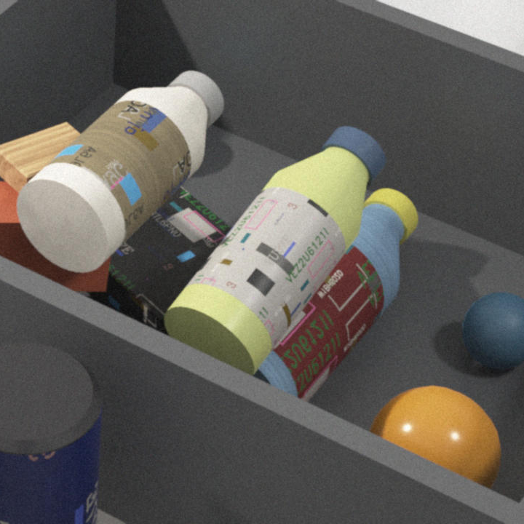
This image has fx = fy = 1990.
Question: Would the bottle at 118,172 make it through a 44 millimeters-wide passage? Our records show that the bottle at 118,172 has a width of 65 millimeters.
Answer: No.

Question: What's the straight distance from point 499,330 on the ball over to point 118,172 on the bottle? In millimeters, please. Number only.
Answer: 270

